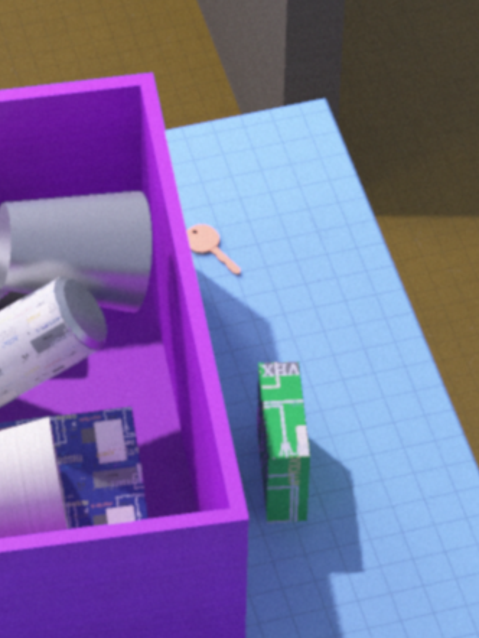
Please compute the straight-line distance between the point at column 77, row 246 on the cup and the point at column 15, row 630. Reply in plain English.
The Euclidean distance from the point at column 77, row 246 on the cup to the point at column 15, row 630 measures 25 cm.
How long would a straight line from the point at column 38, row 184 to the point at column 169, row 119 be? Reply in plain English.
A straight line from the point at column 38, row 184 to the point at column 169, row 119 would be 139 cm long.
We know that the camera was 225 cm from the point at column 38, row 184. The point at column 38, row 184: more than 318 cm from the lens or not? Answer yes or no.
no
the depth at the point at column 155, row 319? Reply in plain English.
Along the camera's viewing axis, the point at column 155, row 319 is 228 cm out.
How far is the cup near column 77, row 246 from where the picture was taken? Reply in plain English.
In camera coordinates, the cup near column 77, row 246 has a depth of 208 cm.
